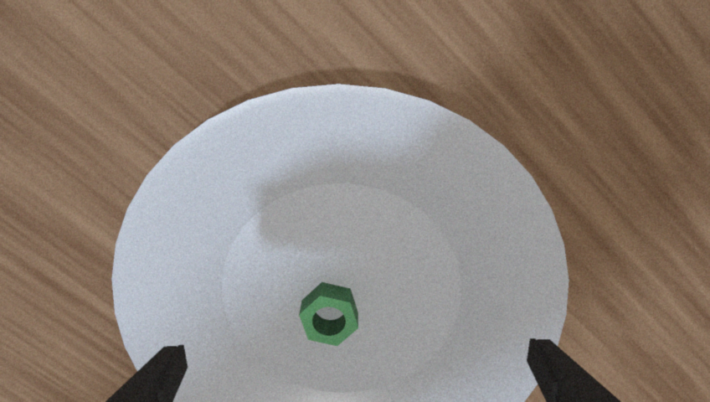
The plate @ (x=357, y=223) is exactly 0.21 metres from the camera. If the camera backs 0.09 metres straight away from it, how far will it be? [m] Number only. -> 0.3
